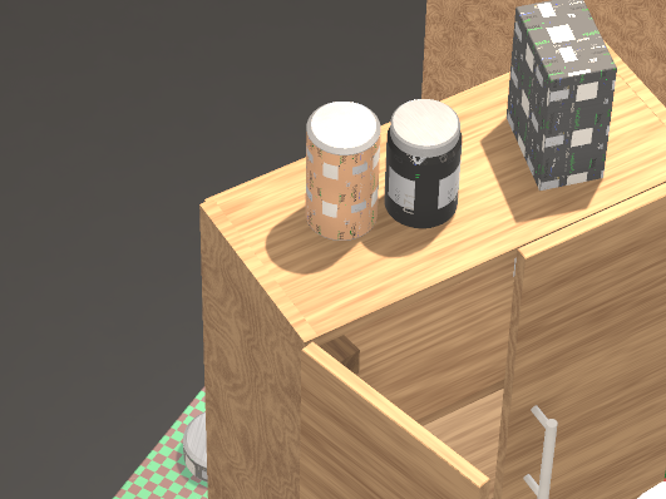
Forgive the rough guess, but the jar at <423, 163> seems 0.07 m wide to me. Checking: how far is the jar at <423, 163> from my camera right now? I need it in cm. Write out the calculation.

Physical span ≈ 6.5 cm
Edge pixels: (387, 162), (459, 165)
Span in the image = √((459 - 387)² + (165 - 162)²) = 72 px
Focal length ≈ 2890 px
Distance = focal length × physical span / span in the image = 2890 × 6.5 / 72 = 260.9 cm
